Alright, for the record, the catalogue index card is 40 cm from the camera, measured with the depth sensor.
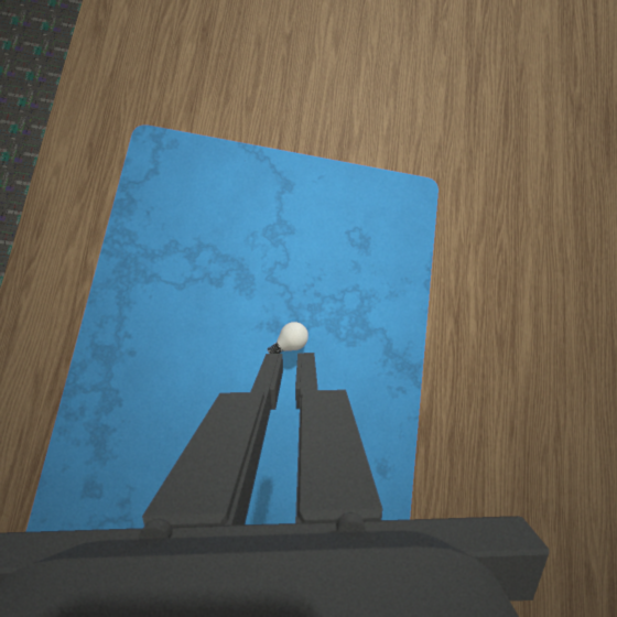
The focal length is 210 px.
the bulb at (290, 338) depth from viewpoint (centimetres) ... 21.8
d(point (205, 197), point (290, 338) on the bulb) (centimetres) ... 20.2
